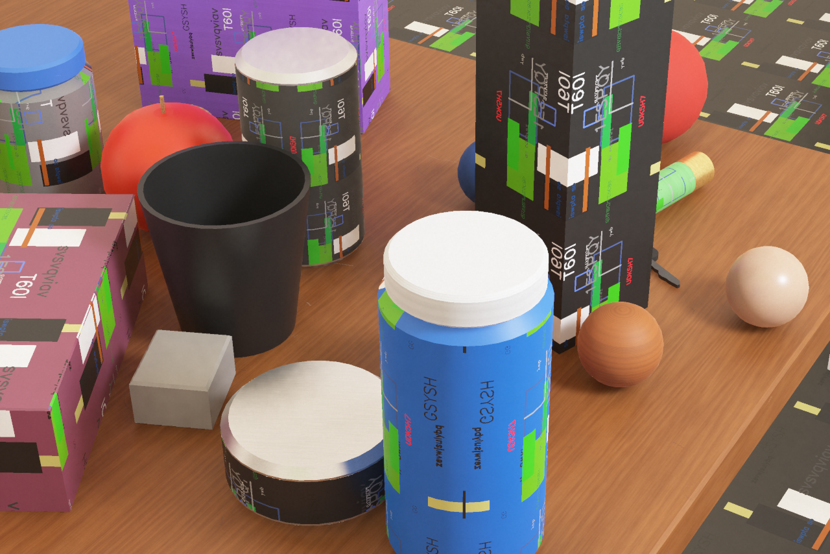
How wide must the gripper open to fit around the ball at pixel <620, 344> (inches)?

My estimate is 1.7 inches.

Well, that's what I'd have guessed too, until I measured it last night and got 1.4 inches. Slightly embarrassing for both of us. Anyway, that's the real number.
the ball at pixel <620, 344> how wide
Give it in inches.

From what you told me, 1.4 inches.

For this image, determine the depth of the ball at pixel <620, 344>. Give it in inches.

The camera is 23.9 inches from the ball at pixel <620, 344>.

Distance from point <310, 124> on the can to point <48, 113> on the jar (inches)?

Straight line: 5.6 inches.

